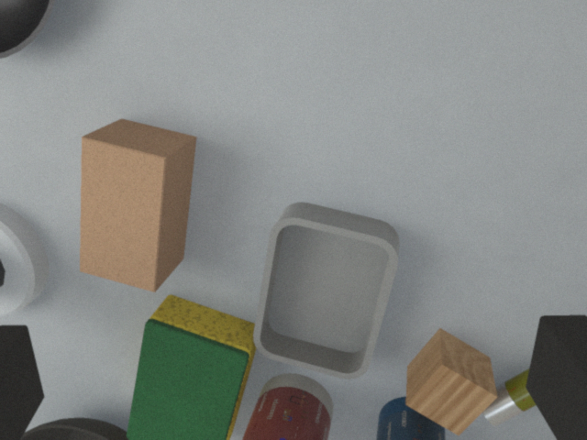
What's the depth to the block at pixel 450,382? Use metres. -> about 0.334 m
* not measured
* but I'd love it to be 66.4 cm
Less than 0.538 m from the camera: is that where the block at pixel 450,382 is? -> yes
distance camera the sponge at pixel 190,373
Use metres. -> about 0.374 m
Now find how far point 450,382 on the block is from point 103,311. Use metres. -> about 0.256 m
